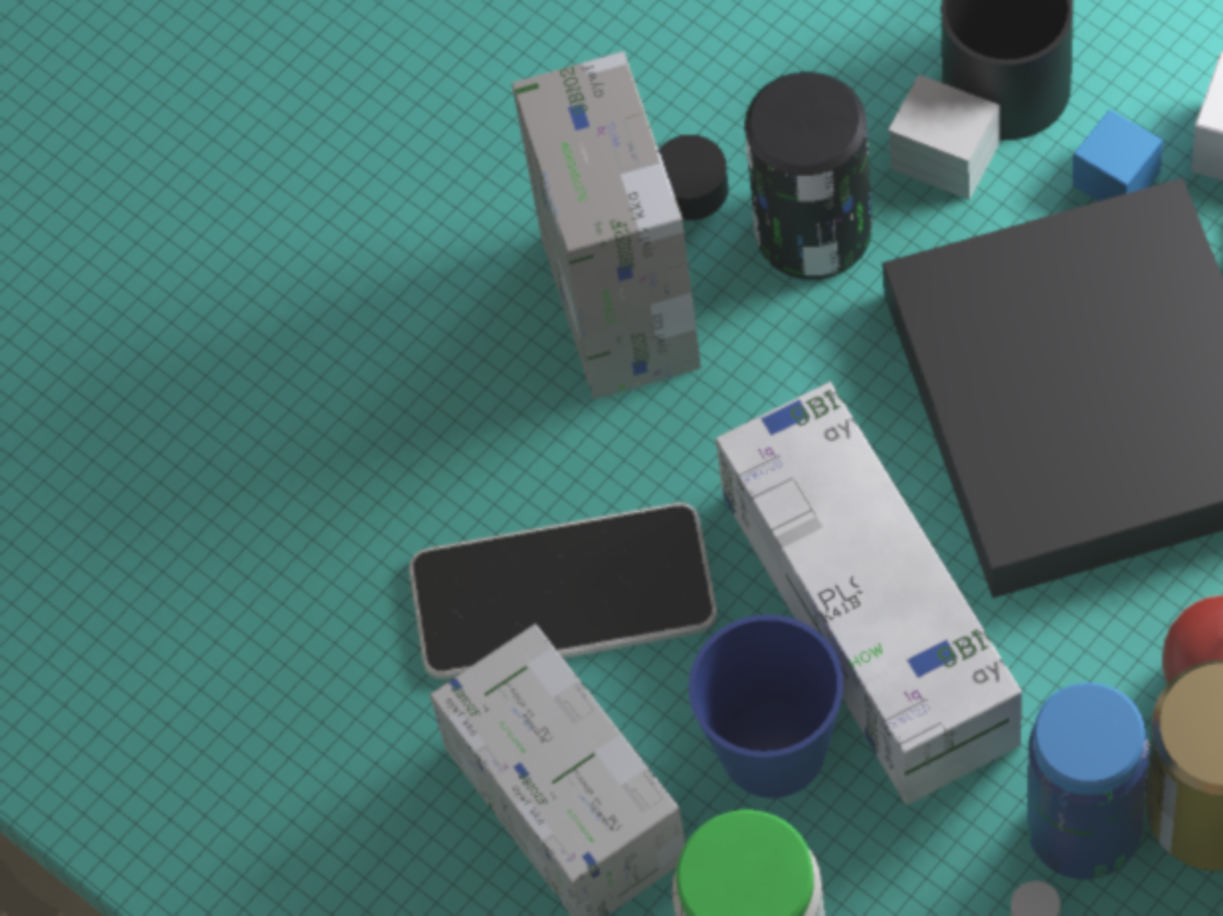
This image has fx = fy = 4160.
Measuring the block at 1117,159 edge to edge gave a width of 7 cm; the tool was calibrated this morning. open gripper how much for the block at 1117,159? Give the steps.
Actual size ≈ 7.0 cm (given)
Answer: 7.0 cm
